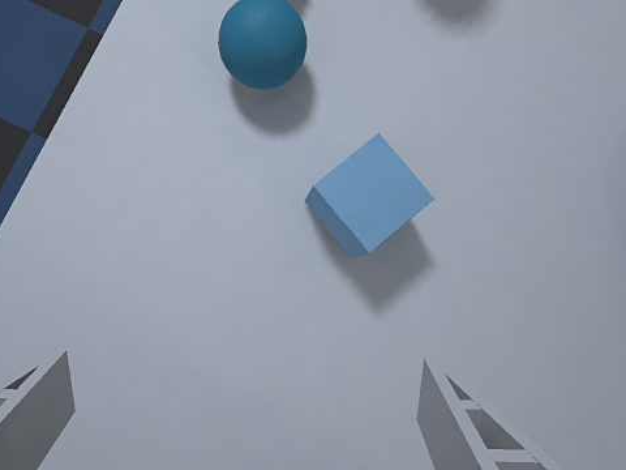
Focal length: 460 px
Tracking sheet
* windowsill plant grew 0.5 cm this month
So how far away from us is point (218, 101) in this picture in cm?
21.9 cm

